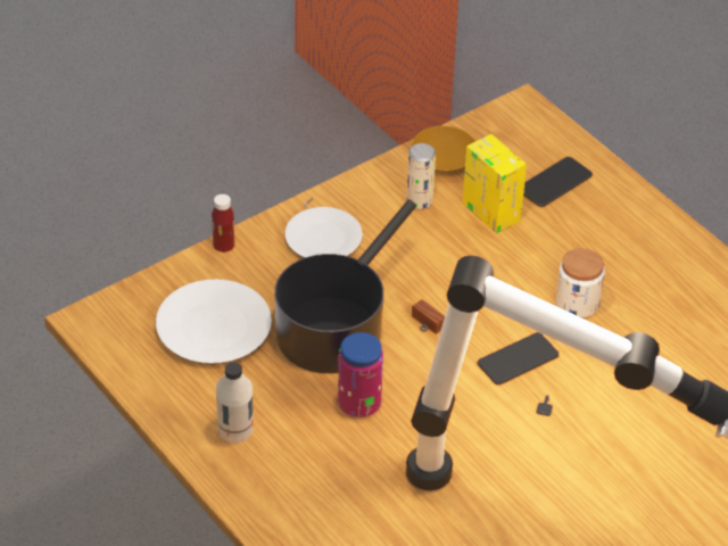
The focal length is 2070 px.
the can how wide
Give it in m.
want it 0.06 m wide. Approximately 0.05 m.
